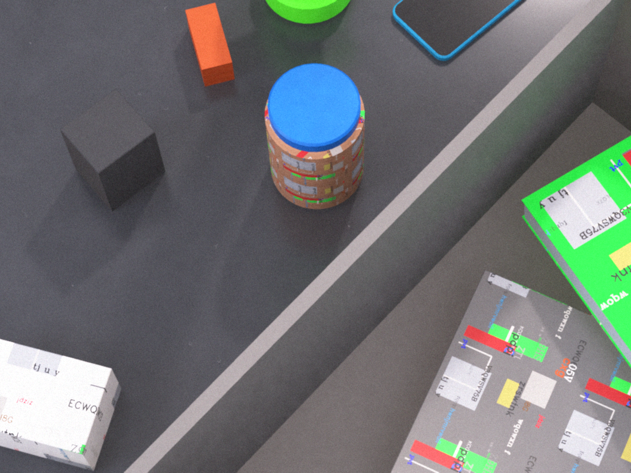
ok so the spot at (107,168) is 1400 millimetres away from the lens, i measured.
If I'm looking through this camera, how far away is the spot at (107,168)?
1400 millimetres.

